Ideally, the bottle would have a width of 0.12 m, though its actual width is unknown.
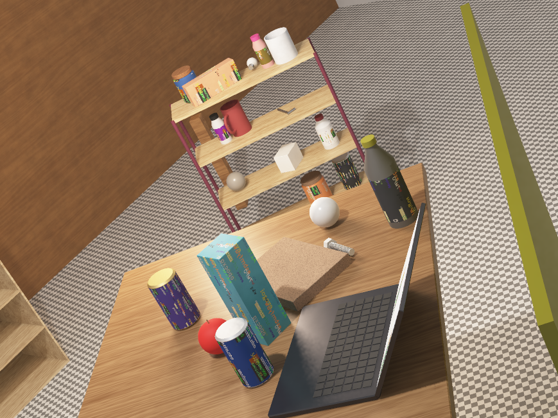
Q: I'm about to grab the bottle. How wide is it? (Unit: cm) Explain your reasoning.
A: Distance ≈ 224.9 cm
Edge pixels: (372, 187), (401, 174)
Apparent span = sqrt((401 - 372)^2 + (187 - 174)^2) = 32 px
Focal length ≈ 1100 px
Actual span = distance * apparent span / focal length = 224.9 * 32 / 1100 = 6.5 cm
